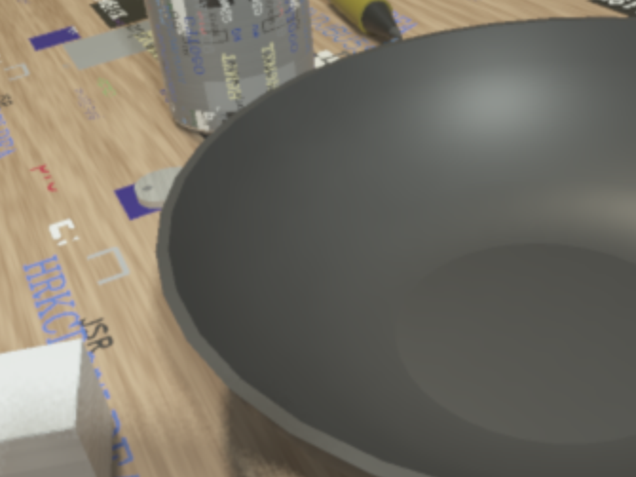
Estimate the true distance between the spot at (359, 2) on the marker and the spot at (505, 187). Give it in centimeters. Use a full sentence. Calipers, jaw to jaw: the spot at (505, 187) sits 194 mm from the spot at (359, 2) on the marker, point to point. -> The vector from the spot at (359, 2) on the marker to the spot at (505, 187) has a length of 19.4cm.
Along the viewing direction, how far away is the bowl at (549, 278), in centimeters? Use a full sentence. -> In camera coordinates, the bowl at (549, 278) has a depth of 25.5cm.
